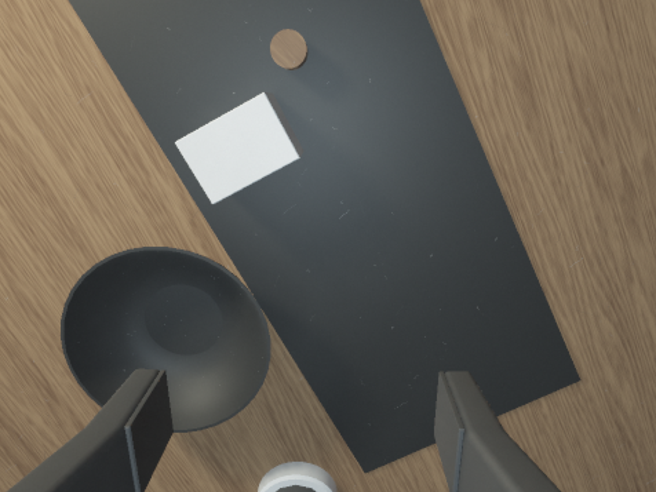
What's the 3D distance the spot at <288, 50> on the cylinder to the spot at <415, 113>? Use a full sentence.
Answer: Measured in 3D, the distance from the spot at <288, 50> on the cylinder to the spot at <415, 113> is 12 centimeters.
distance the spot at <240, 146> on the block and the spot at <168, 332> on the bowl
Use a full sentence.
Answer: Measured in 3D, the distance from the spot at <240, 146> on the block to the spot at <168, 332> on the bowl is 21.2 centimeters.
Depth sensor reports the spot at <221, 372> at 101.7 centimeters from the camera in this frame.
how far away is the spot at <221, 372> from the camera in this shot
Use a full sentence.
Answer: The camera depth at the spot at <221, 372> is 101.7 centimeters.
